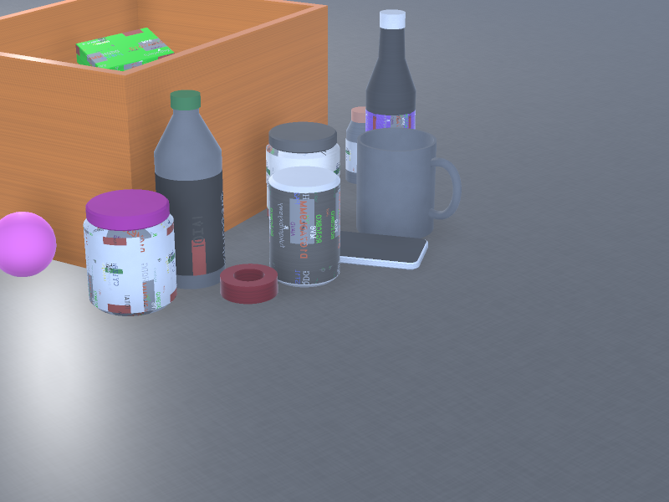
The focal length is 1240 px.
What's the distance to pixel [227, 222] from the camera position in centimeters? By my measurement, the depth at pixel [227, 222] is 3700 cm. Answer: About 142.4 cm, going by the photo. Is 3700 cm a typo?
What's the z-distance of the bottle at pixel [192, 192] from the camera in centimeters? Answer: 123.6 cm
